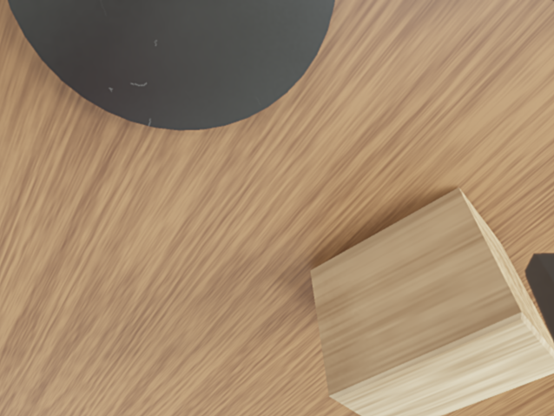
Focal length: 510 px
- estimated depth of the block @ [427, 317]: 0.18m
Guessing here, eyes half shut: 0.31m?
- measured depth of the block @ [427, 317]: 0.18m
